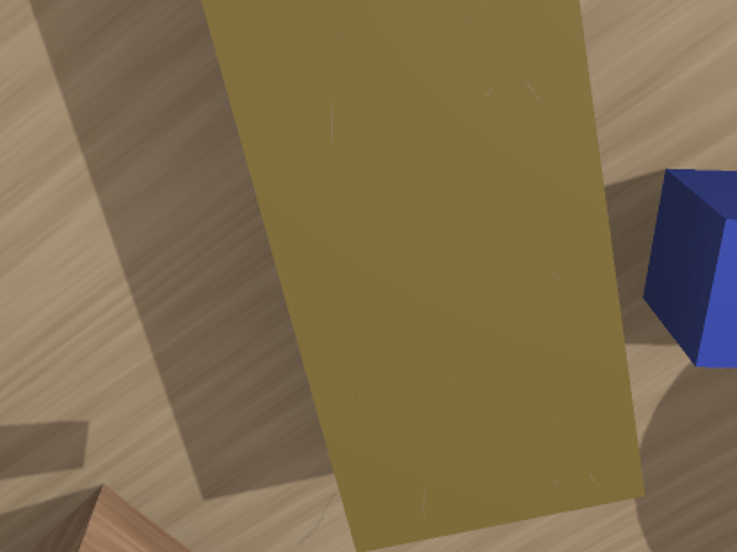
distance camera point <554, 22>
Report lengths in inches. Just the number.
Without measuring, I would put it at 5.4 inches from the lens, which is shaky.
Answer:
6
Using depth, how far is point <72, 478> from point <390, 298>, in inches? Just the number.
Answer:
4
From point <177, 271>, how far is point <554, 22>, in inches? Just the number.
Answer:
3.8
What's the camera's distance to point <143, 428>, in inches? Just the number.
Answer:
8.6
